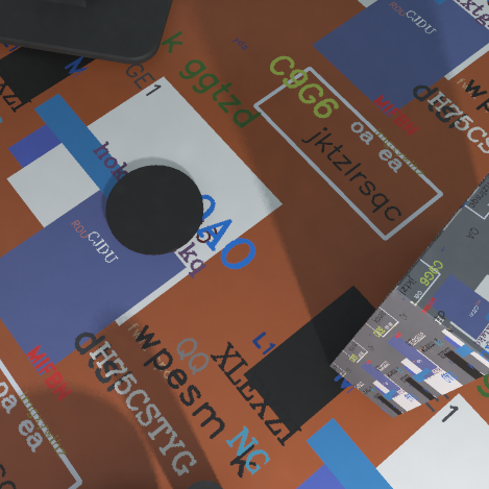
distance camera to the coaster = 56.3 cm
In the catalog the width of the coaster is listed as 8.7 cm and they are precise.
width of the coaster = 8.7 cm
